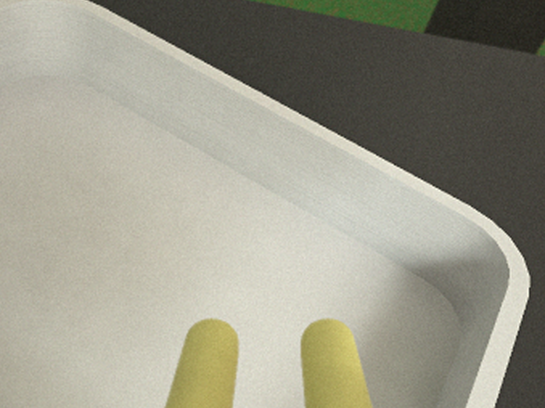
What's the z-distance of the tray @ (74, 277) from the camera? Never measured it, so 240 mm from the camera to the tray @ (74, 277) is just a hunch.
209 mm
